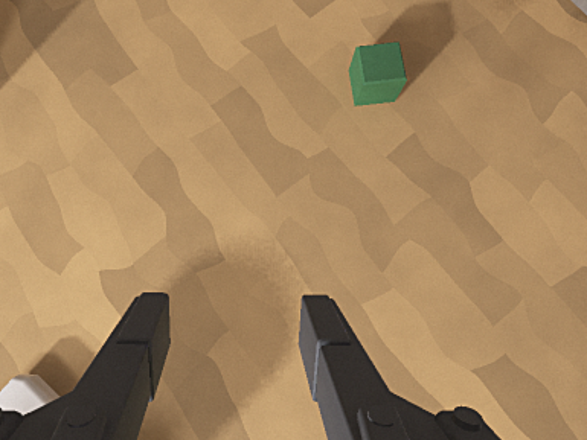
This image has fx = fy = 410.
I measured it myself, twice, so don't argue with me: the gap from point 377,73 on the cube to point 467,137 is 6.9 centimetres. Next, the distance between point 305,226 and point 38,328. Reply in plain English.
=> It comes to 16.2 centimetres.
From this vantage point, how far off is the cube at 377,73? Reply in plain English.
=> It's 23.8 centimetres away.
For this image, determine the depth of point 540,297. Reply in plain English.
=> 23.7 centimetres.
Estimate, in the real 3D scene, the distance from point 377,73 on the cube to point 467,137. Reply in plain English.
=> The stated value is 6.9 centimetres.
